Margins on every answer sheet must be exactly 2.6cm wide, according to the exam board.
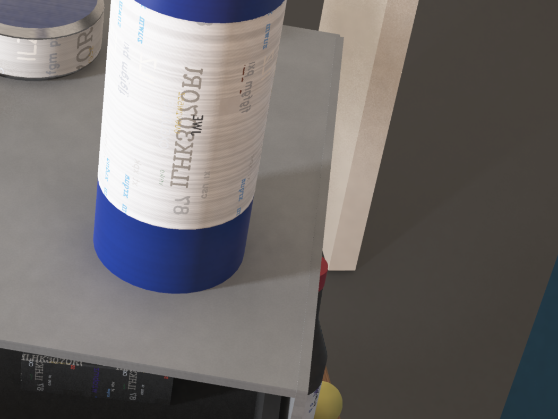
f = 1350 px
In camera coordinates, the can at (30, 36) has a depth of 74.8cm.
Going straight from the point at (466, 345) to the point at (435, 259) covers 23.6cm.
